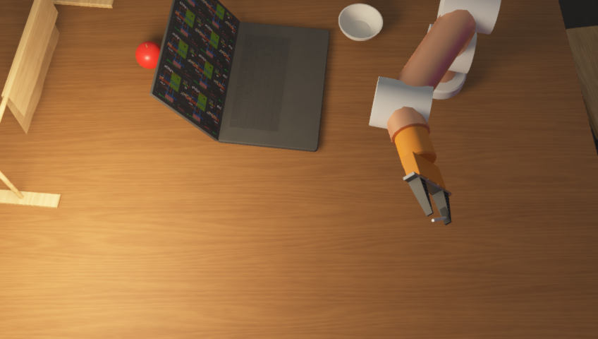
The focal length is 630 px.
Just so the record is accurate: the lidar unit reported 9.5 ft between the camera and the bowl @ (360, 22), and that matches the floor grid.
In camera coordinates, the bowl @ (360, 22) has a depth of 9.5 ft.
